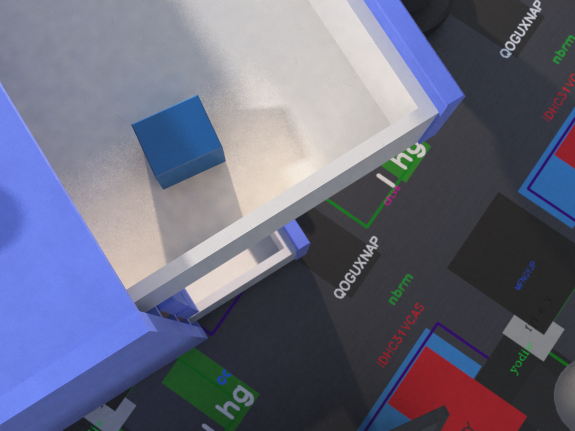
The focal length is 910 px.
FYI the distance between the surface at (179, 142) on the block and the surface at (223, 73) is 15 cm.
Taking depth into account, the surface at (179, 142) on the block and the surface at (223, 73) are 15 cm apart.
